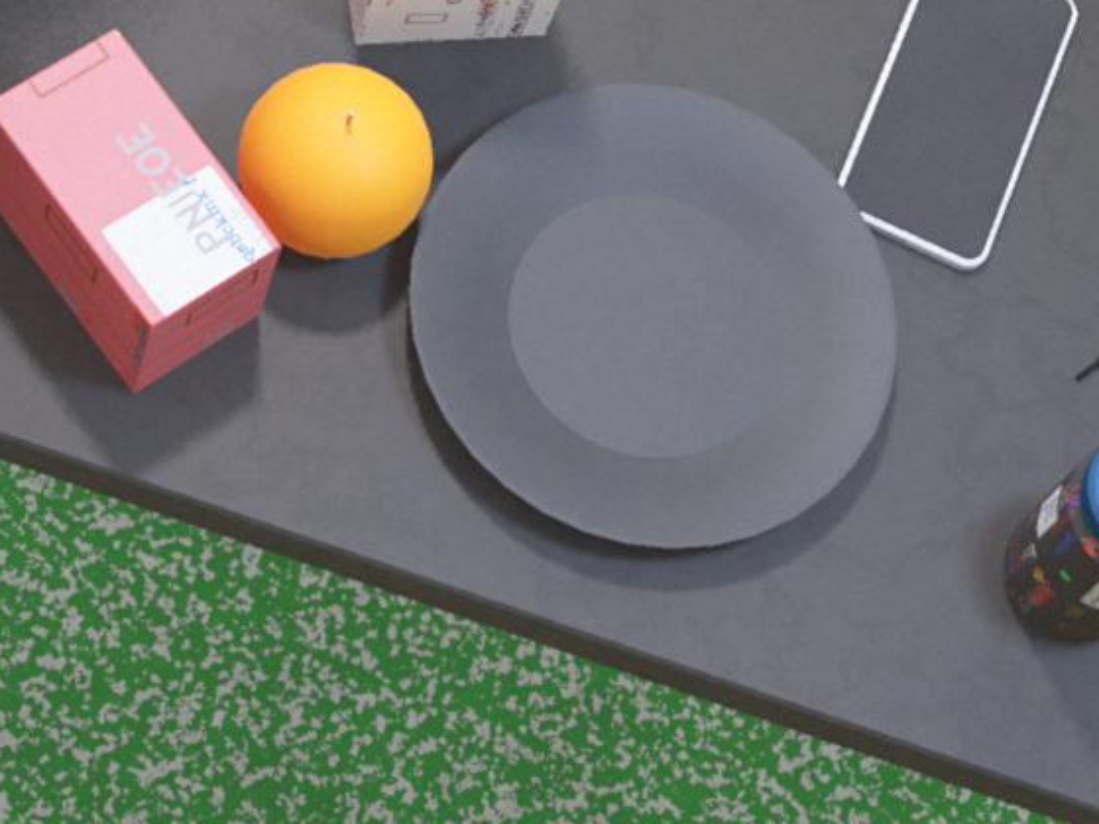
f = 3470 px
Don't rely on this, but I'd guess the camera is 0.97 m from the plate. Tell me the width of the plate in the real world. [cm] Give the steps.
Depth ≈ 152.8 cm
Edges: (479, 140), (828, 489)
Size in pixels = sqrt((828 - 479)^2 + (489 - 140)^2) = 494 px
Physical size = depth * size in pixels / focal length = 152.8 * 494 / 3470 = 21.8 cm
